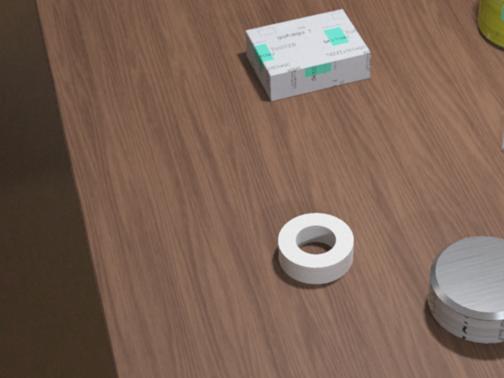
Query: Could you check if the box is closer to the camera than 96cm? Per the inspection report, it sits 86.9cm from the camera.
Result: yes
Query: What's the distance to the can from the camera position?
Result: 71.4cm
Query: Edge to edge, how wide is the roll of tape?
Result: 4.4cm
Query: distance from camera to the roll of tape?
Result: 74.4cm
